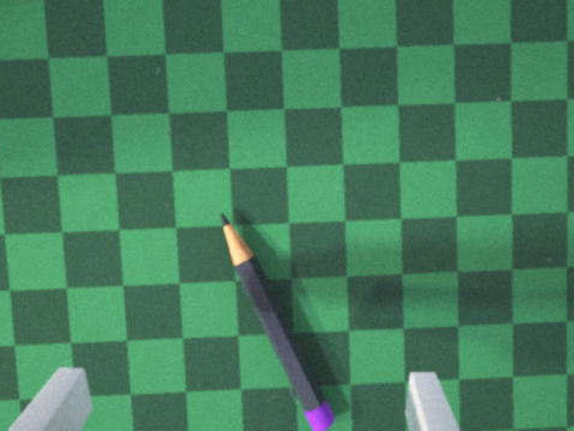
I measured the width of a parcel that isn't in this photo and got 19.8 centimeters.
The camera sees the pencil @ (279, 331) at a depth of 19.2 centimeters.
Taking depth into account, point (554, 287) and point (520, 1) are 12.1 centimeters apart.
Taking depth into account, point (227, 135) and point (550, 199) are 13.9 centimeters apart.
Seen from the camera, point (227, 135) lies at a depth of 19.7 centimeters.
